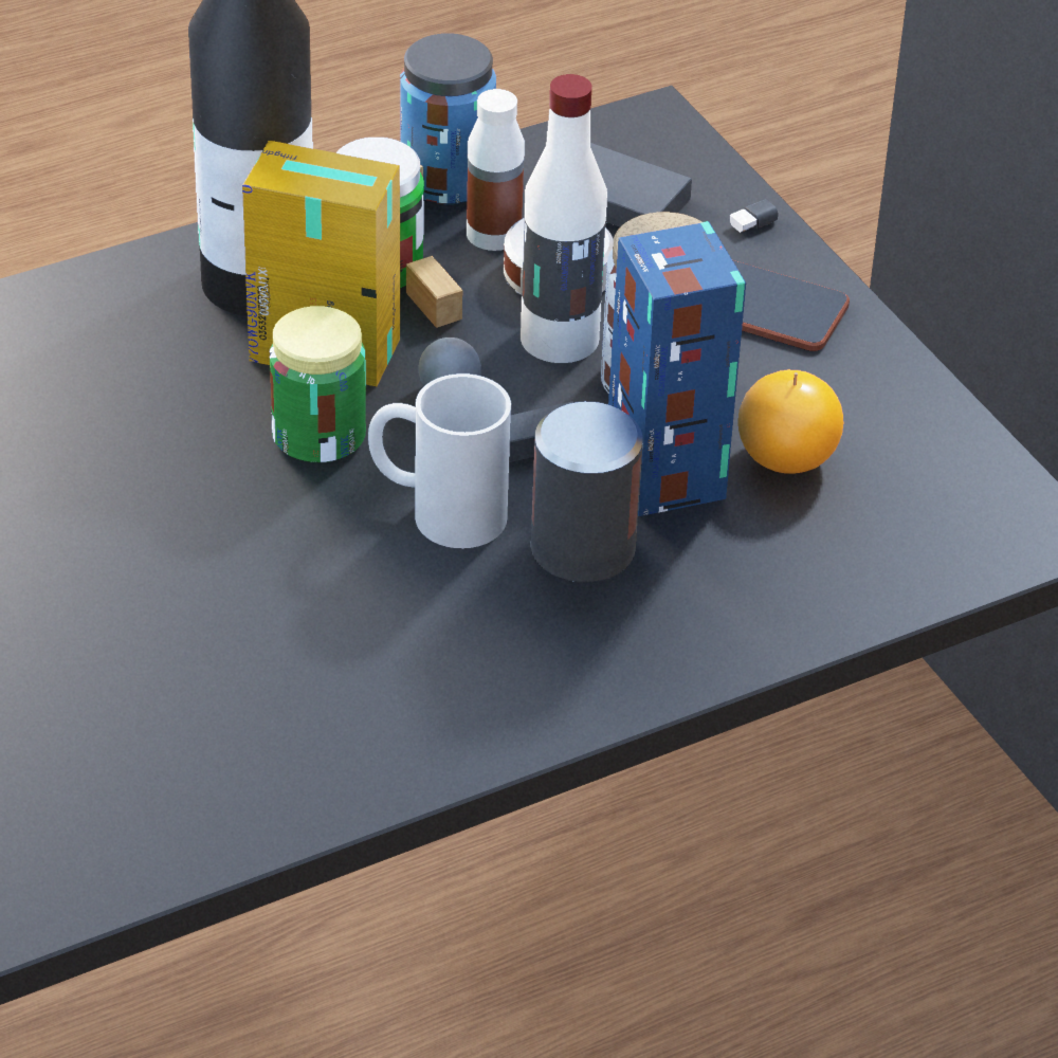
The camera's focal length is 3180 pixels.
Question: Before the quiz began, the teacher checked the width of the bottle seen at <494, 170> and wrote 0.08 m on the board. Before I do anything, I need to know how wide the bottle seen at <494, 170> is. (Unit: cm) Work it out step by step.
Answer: Physical size ≈ 8.0 cm (your figure)
So the width is 8.0 cm.
